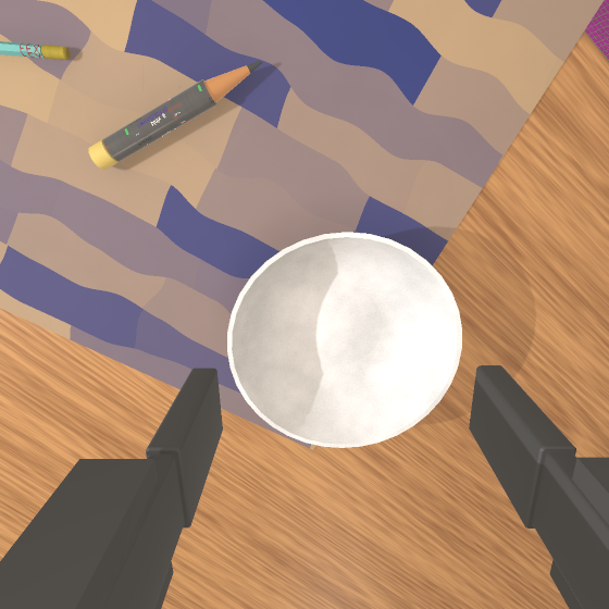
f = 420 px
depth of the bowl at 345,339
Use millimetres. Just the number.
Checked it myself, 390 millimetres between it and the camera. 390
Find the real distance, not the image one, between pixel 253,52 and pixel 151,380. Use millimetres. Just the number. 303
